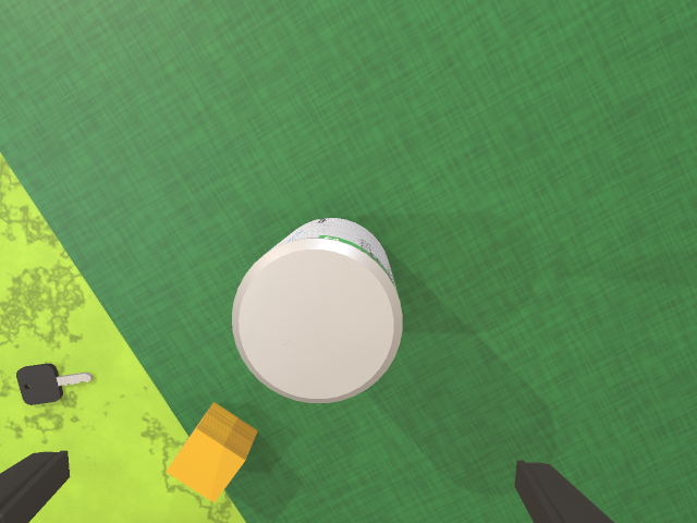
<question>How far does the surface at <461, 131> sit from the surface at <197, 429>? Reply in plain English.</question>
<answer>They're about 24.2 cm apart.</answer>
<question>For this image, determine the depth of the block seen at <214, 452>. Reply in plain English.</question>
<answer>Close to 30.2 cm.</answer>
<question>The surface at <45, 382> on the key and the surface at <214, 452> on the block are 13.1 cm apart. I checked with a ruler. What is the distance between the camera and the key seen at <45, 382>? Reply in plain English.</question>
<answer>Depth: 33.3 cm.</answer>
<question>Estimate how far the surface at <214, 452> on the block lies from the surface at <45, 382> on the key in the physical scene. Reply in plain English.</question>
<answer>Straight line: 13.1 cm.</answer>
